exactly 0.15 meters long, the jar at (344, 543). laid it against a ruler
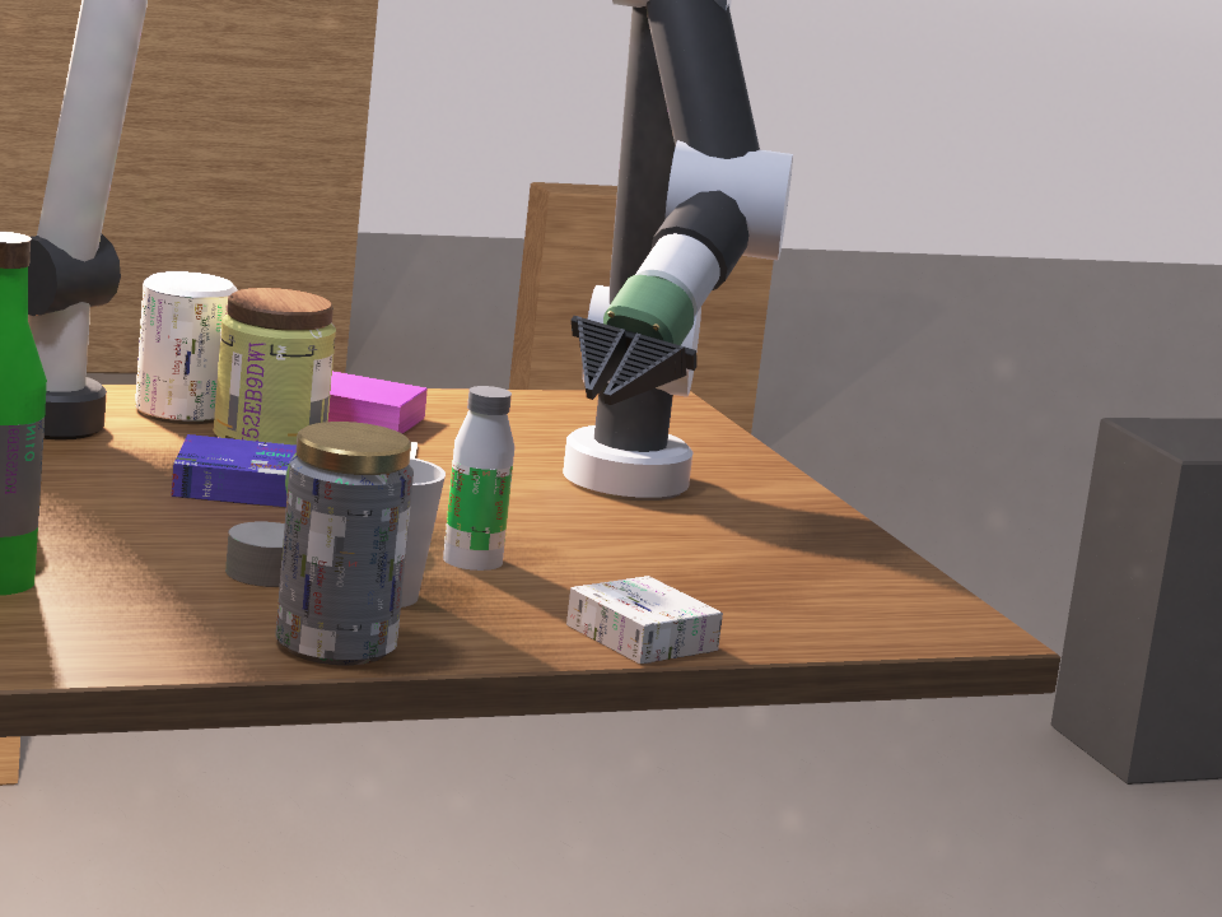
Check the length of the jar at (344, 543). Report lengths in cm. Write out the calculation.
True size = 15.0 cm (from the question)
No estimate is needed, so the answer is 15.0 cm.
